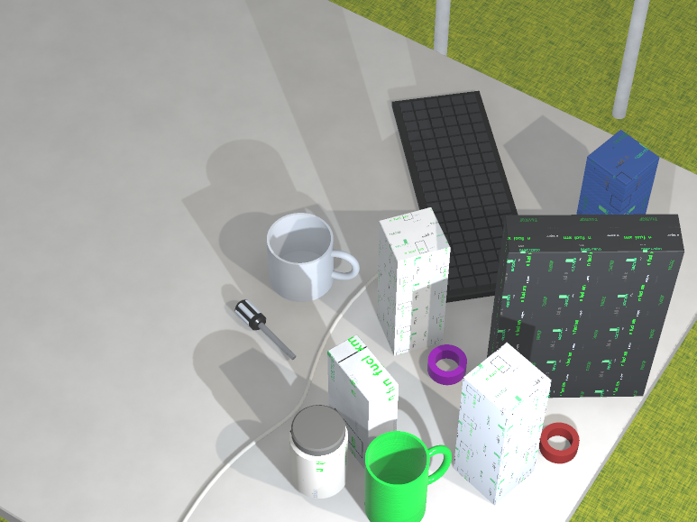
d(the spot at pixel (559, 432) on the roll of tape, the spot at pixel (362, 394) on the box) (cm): 29
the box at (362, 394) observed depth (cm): 176
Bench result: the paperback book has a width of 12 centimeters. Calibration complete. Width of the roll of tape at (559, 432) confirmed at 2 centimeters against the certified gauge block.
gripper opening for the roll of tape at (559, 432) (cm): 2
